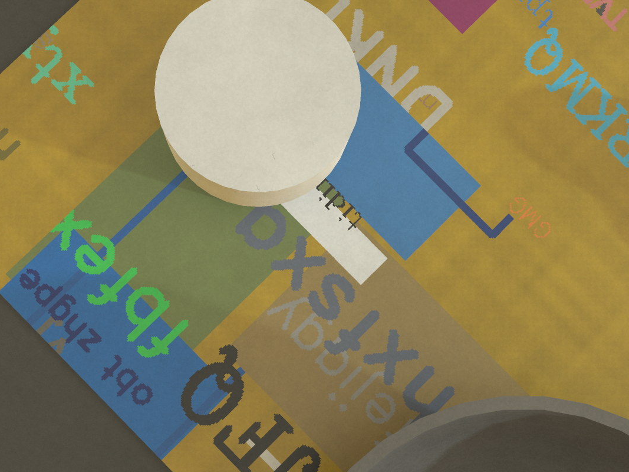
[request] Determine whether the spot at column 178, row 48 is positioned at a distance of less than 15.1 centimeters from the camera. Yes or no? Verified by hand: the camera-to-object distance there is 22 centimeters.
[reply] no
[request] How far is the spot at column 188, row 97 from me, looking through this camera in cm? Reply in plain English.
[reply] Depth: 21.9 centimeters.
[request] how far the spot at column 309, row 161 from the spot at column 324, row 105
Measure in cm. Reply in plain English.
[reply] I get 1.1 centimeters.
